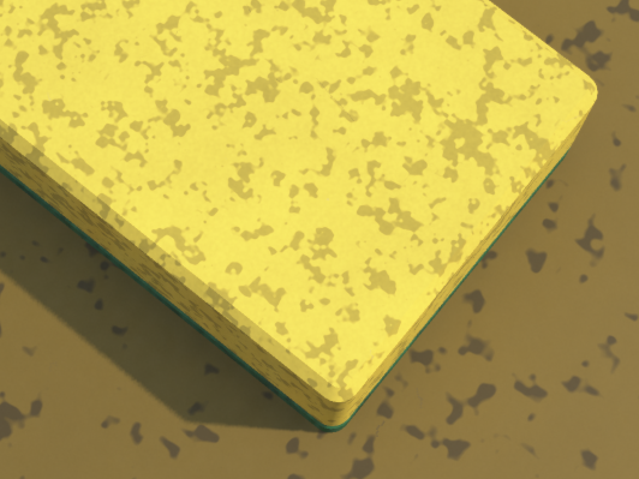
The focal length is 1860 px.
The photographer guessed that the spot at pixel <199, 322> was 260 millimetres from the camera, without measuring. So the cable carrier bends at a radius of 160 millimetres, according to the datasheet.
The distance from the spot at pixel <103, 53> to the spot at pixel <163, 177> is 24 millimetres.
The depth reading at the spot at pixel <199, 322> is 326 millimetres.
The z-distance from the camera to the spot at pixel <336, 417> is 317 millimetres.
